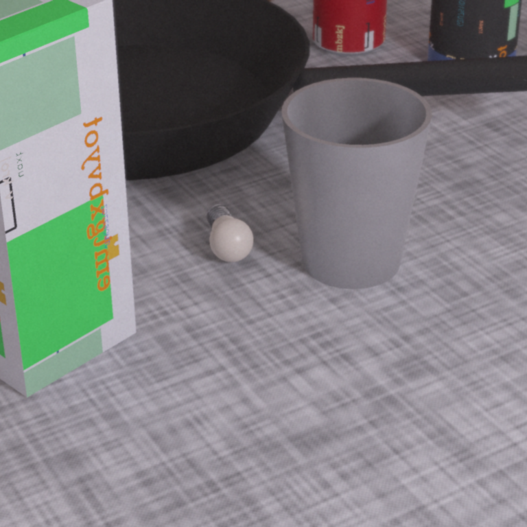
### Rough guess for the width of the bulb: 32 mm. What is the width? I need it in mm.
roughly 22 mm

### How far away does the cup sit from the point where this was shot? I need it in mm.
roughly 697 mm

